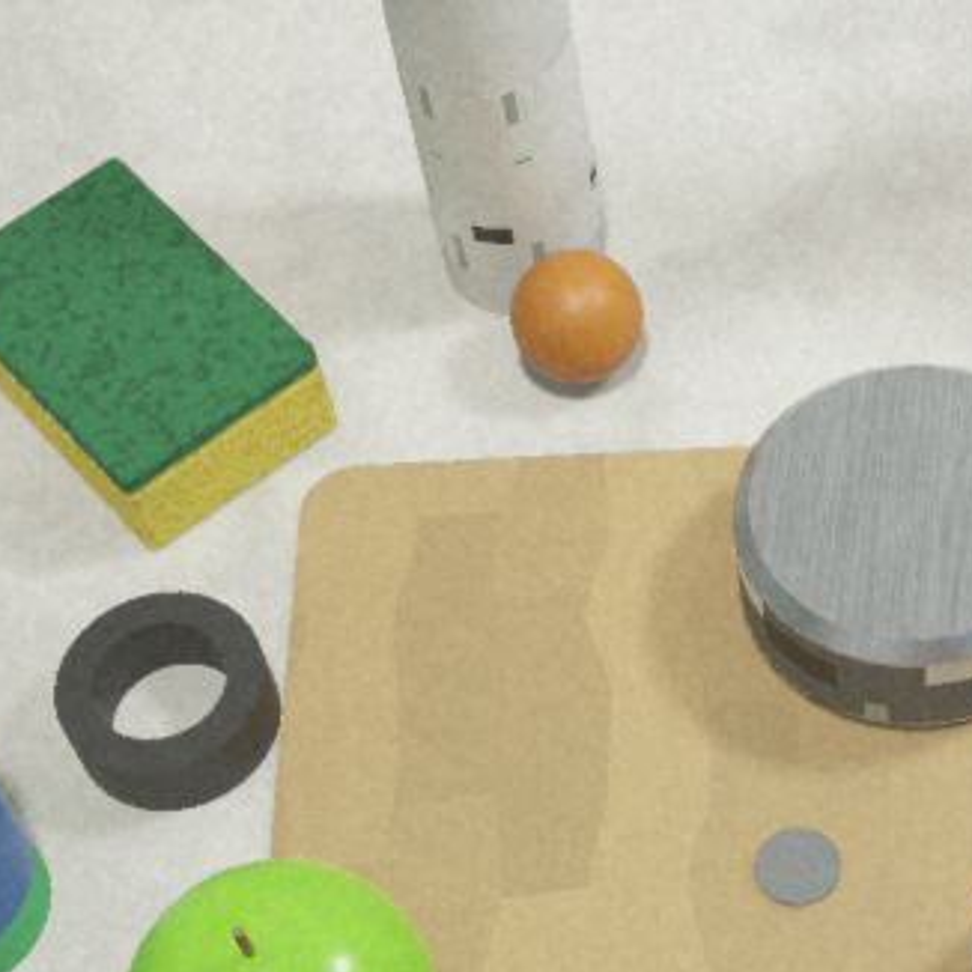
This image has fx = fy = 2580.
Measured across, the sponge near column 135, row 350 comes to 6 cm.
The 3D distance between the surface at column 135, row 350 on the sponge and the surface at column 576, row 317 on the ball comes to 11 cm.
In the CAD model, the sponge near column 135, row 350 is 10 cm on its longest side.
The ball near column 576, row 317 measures 3 cm across.
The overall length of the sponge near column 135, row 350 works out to 10 cm.
